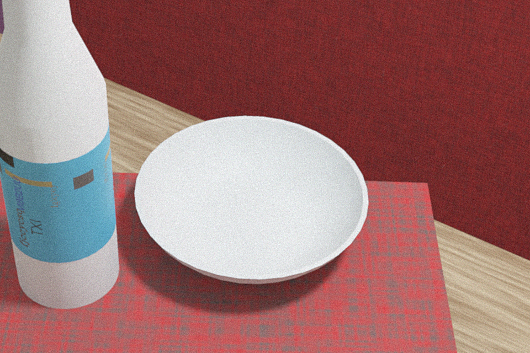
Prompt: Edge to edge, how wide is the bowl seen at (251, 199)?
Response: 5.6 inches.

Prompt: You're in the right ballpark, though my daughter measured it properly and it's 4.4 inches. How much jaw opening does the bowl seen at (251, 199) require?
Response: 4.4 inches.

